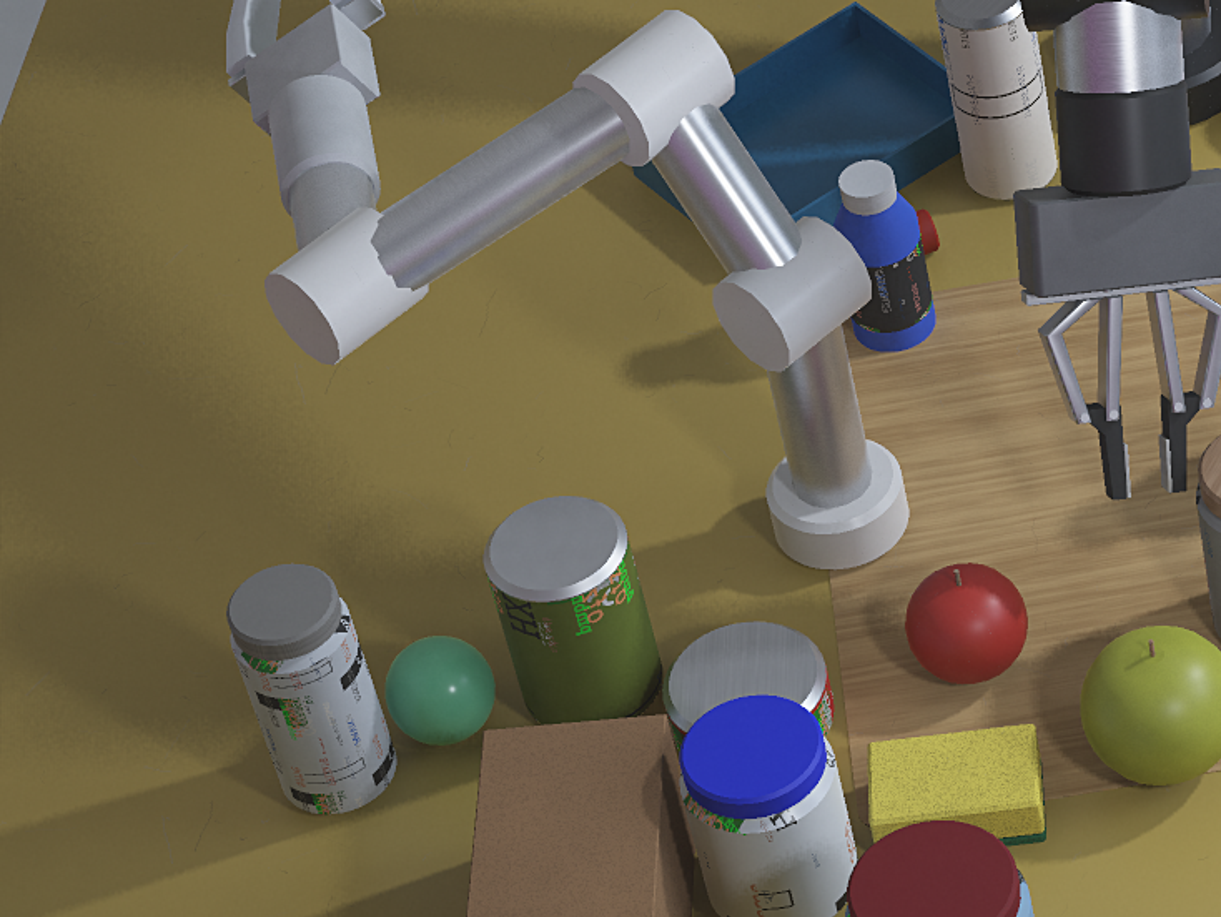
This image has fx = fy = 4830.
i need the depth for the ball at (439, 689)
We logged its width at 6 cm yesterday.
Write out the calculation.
Physical span ≈ 6.0 cm (from the question)
Edges: (385, 690), (494, 690)
Apparent span = 494 − 385 = 109 px
Distance = focal length × physical span ÷ apparent span = 4830 × 6.0 ÷ 109 = 265.9 cm
